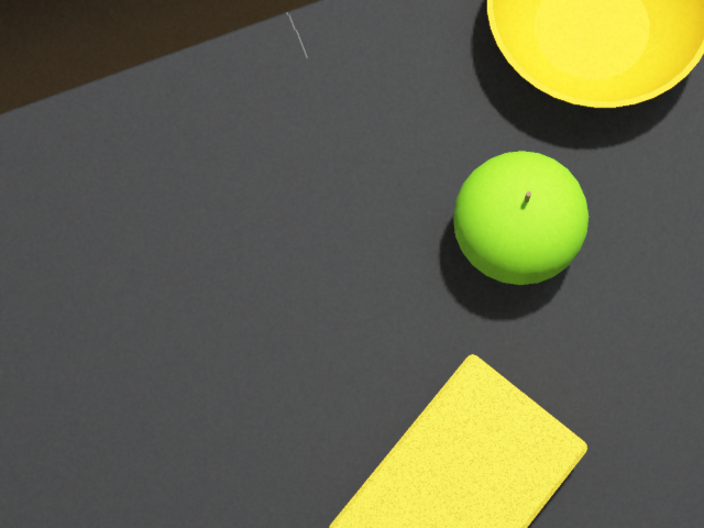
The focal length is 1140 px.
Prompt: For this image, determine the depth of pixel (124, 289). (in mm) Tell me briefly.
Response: I'd estimate 591 mm.

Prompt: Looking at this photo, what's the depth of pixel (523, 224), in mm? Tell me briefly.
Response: Depth: 528 mm.

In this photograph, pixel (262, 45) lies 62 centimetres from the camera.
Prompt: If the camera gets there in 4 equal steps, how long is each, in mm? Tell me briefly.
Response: That comes to 155 mm.

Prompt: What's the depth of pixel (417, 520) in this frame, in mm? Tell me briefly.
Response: That's 530 mm.

